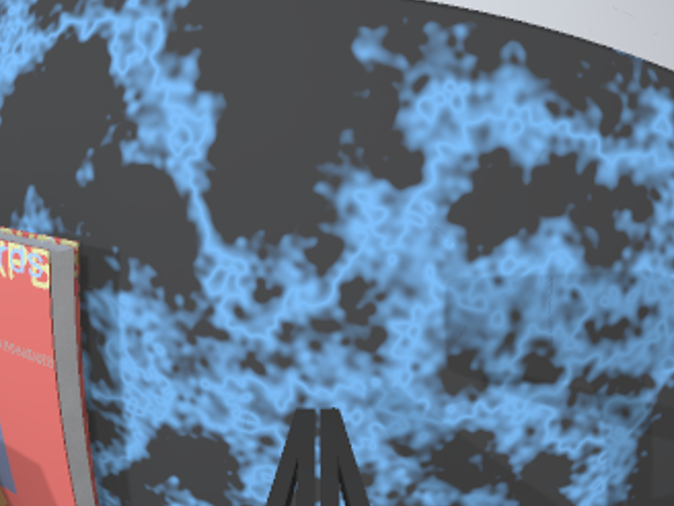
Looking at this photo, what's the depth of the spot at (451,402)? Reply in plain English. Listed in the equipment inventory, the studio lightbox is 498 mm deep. The camera is 130 mm from the spot at (451,402).
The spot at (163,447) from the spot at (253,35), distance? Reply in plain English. That's roughly 136 mm.
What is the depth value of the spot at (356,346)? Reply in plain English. Looks like 131 mm.
